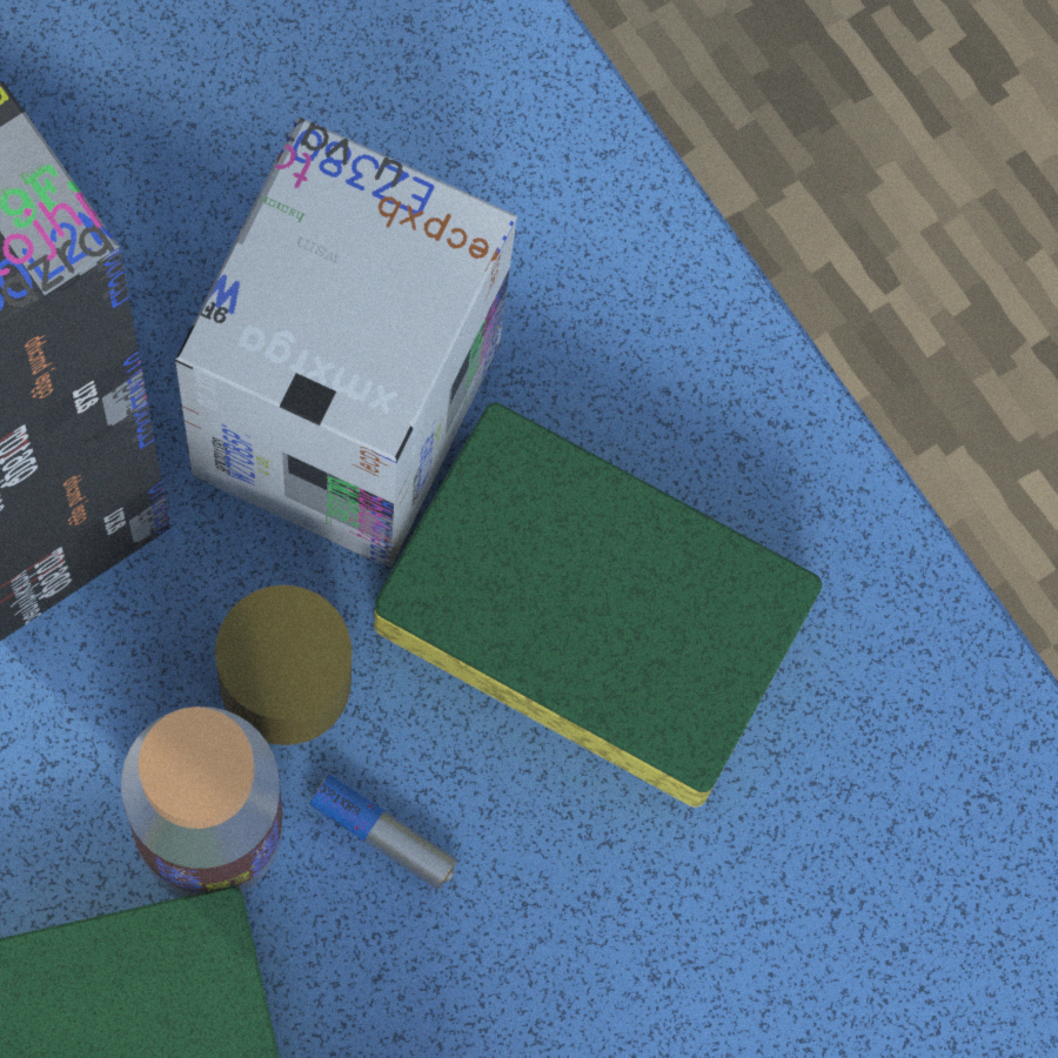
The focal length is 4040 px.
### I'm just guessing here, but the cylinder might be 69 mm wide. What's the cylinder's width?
37 mm

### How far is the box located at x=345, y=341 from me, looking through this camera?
1052 mm

